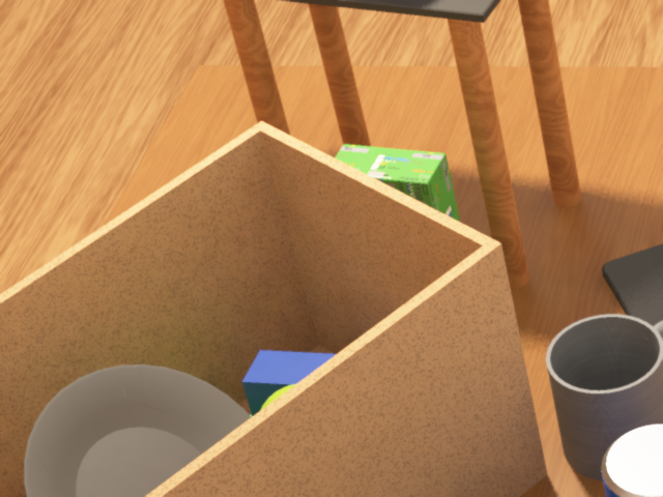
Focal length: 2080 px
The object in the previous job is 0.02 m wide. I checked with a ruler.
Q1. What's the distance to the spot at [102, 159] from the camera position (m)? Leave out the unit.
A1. 3.08

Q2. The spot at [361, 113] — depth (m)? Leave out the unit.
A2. 1.84

